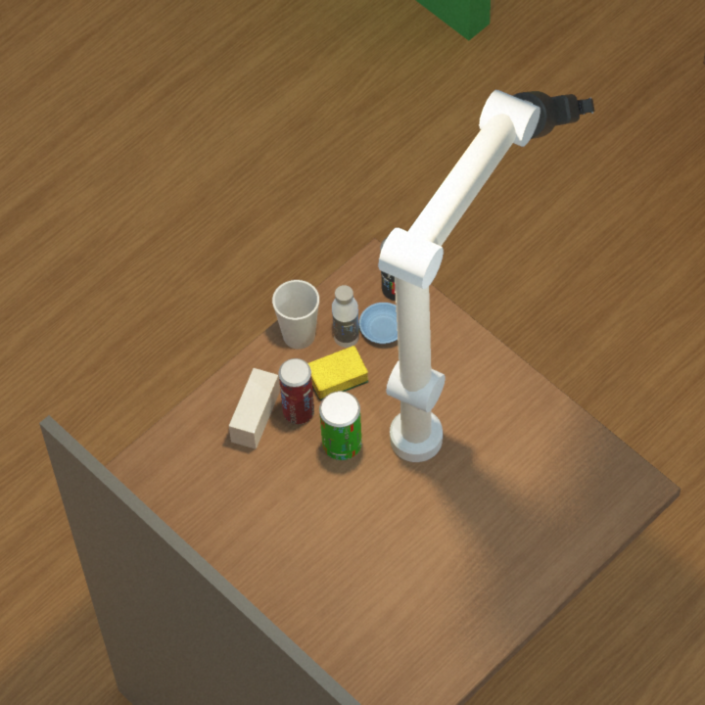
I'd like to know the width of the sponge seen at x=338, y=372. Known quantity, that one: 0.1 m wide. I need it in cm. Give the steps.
Physical size = 10.0 cm (from the question)
Answer: 10.0 cm
